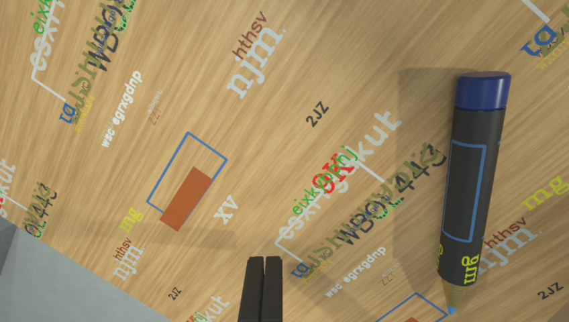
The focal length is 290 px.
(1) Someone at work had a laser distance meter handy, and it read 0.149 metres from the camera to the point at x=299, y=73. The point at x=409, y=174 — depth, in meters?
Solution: 0.161 metres.
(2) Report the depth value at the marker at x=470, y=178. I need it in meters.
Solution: 0.137 metres.
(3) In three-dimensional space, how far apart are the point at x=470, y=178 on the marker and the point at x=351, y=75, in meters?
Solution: 0.074 metres.
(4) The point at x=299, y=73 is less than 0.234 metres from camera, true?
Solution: Yep.
